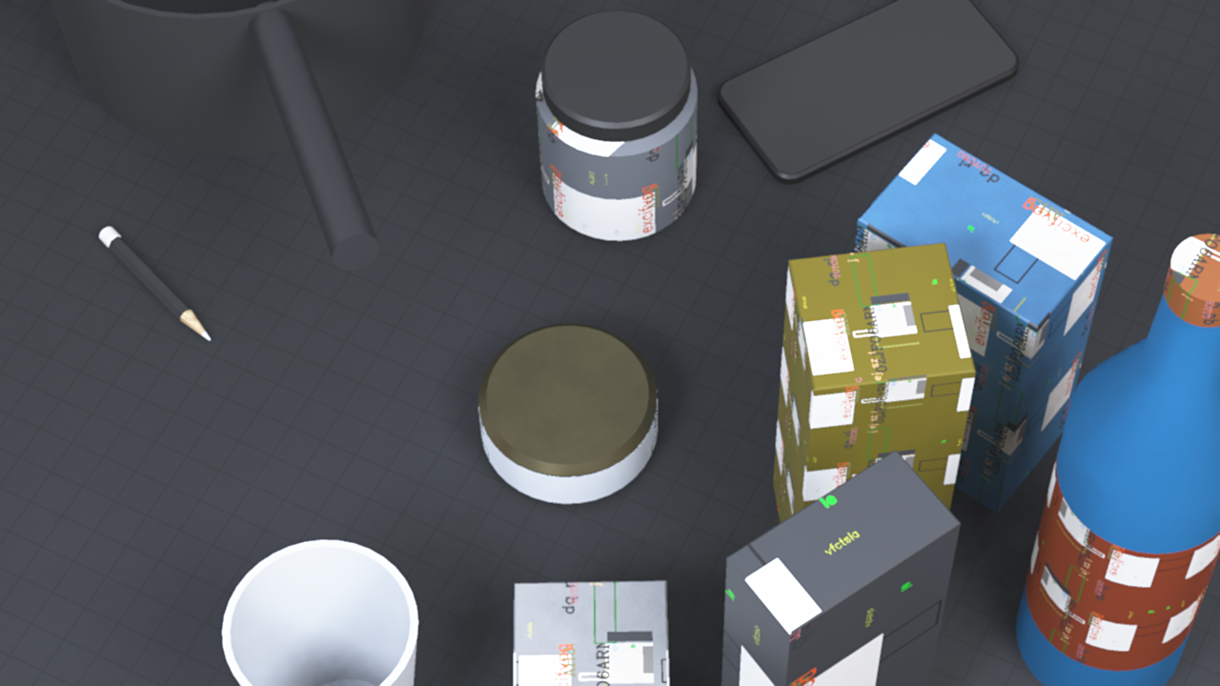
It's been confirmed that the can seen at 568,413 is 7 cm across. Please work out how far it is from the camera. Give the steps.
Physical size ~ 7.0 cm (your figure)
Endpoints: (479, 413), (657, 413)
Apparent size = 657 - 479 = 178 px
Focal length ~ 2650 px
Depth = focal length * physical size / apparent size = 2650 * 7.0 / 178 = 104.2 cm
